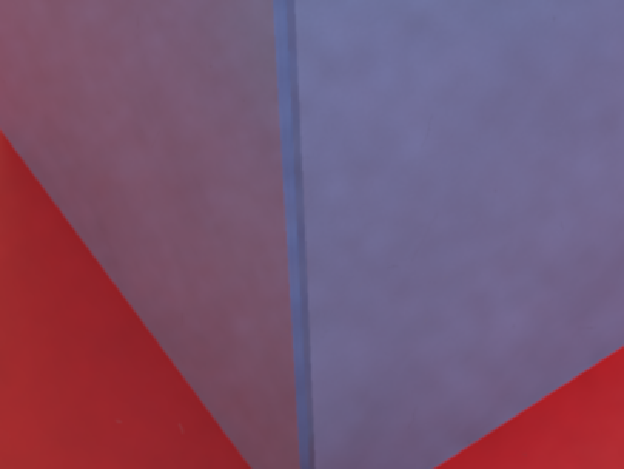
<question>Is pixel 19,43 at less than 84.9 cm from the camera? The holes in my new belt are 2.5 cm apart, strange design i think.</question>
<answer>yes</answer>
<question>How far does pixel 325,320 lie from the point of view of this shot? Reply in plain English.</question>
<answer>In camera coordinates, pixel 325,320 has a depth of 42.5 cm.</answer>
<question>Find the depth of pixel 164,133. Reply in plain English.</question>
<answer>In camera coordinates, pixel 164,133 has a depth of 44.4 cm.</answer>
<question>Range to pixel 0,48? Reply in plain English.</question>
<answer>The z-distance from the camera to pixel 0,48 is 57.9 cm.</answer>
